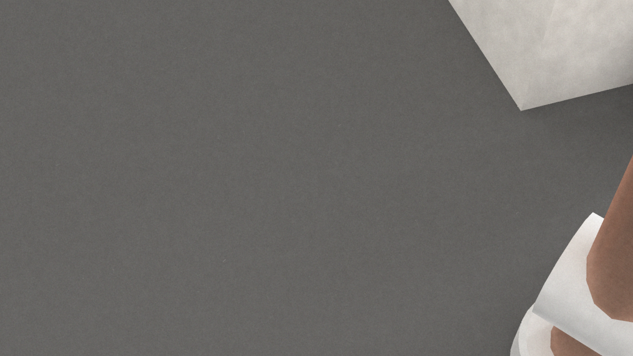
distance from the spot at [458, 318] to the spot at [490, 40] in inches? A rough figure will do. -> It's about 10 inches.
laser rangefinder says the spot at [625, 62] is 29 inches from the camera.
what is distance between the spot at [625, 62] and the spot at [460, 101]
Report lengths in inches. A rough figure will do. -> I get 5 inches.
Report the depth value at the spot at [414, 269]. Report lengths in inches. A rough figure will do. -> It's 25 inches away.
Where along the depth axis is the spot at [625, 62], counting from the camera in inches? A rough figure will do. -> The stated value is 29 inches.
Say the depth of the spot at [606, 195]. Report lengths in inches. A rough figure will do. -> 27 inches from the camera.
